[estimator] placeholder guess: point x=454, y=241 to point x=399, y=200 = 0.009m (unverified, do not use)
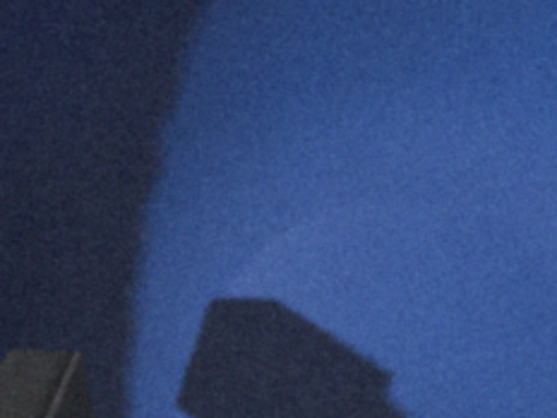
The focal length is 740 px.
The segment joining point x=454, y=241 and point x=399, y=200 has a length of 0.012m.
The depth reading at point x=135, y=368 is 0.123m.
